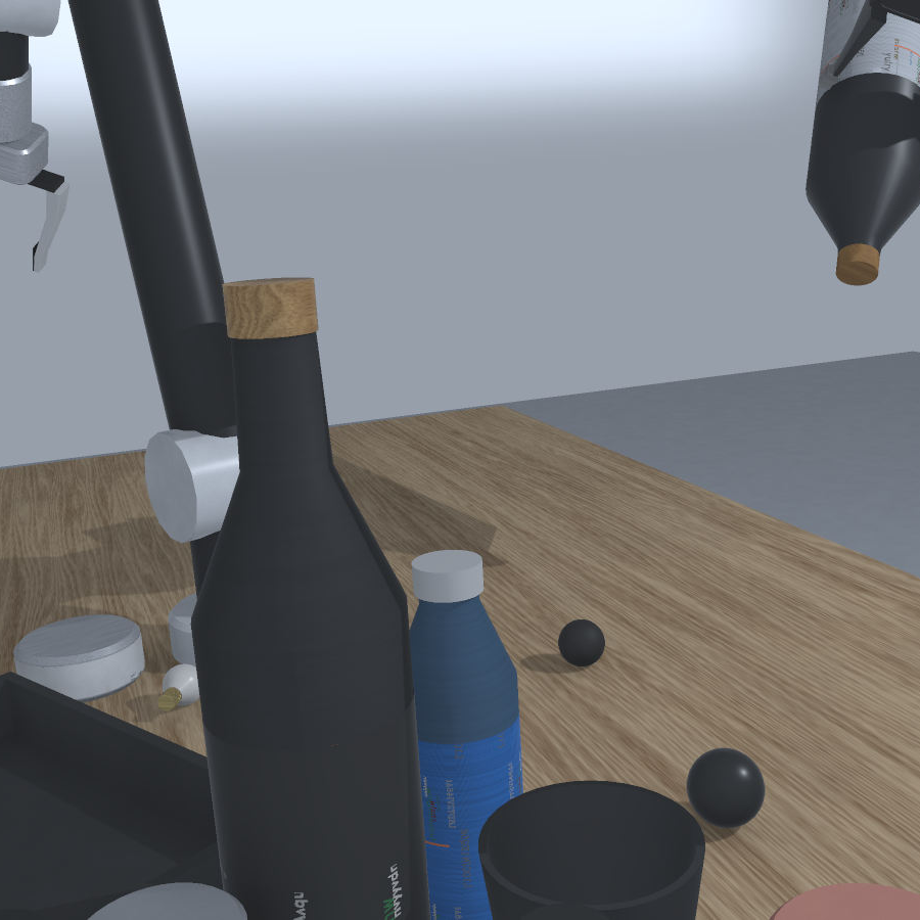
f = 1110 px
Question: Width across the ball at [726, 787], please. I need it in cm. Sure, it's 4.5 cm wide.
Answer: 4.5 cm

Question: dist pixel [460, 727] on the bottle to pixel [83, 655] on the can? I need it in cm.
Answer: ~46.6 cm

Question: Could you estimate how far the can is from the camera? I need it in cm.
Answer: ~88.8 cm

